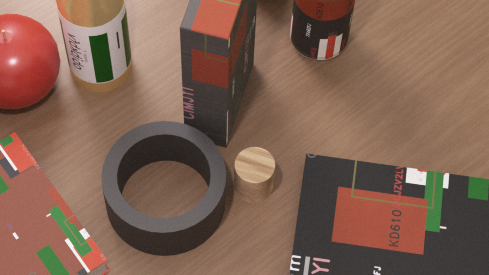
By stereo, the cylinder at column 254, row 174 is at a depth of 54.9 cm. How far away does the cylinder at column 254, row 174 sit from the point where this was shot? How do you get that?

Depth = 54.9 cm (your figure)
So the depth is 54.9 cm.
